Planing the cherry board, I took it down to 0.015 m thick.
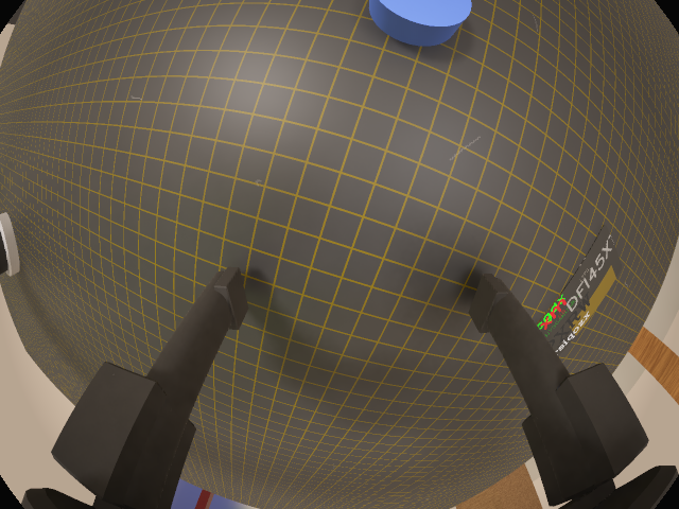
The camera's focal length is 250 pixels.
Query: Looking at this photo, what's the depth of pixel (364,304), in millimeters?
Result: 117 mm, roughly.
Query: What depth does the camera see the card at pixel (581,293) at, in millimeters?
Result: I'd say 109 mm.
